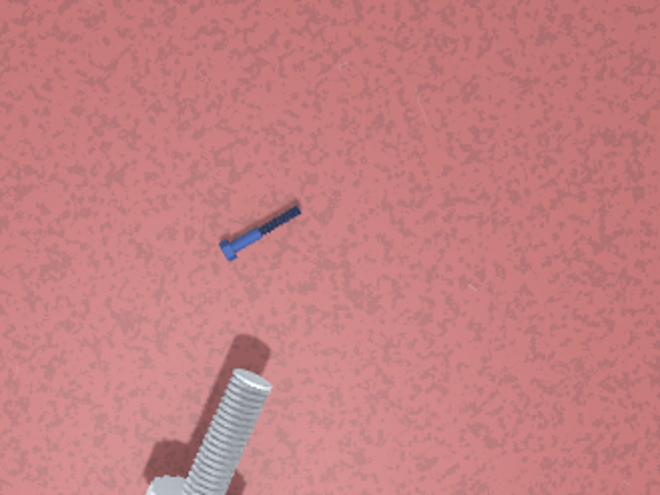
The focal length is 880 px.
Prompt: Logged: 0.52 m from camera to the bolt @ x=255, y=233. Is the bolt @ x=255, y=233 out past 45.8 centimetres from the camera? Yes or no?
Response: Yes.

